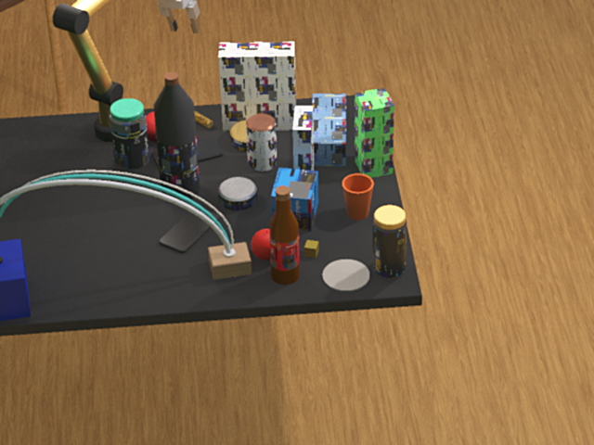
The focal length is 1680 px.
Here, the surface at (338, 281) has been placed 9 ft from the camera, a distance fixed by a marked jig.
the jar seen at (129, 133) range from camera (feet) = 9.6
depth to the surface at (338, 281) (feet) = 9
